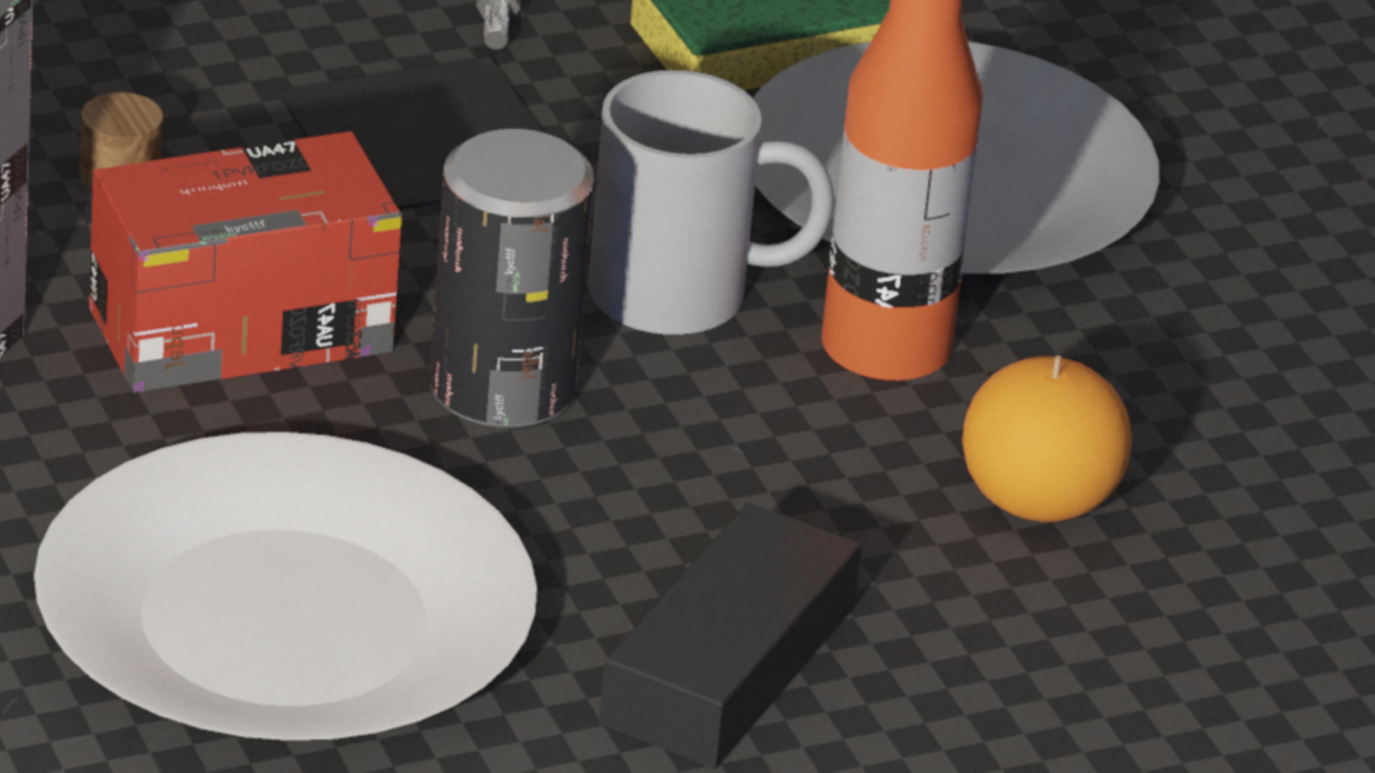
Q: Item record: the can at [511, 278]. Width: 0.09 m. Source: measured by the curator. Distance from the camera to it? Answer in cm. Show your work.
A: True size ~ 9.0 cm (your figure)
Opposite edges: (438, 272), (583, 284)
Size in pixels = sqrt((583 - 438)**2 + (284 - 272)**2) = 145 px
Focal length ~ 6430 px
Distance = focal length * true size / size in pixels = 6430 * 9.0 / 145 = 399.1 cm
